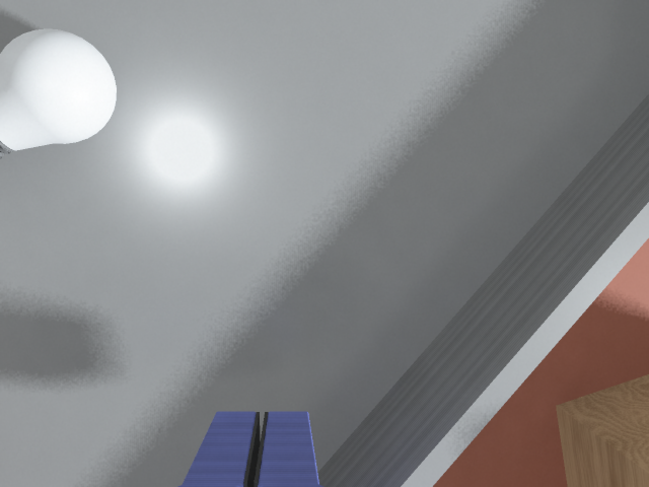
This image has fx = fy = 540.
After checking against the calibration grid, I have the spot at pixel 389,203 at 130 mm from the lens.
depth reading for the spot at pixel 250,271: 126 mm
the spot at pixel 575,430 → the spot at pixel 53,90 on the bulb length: 147 mm
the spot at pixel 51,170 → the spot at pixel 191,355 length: 50 mm
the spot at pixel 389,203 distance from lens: 130 mm
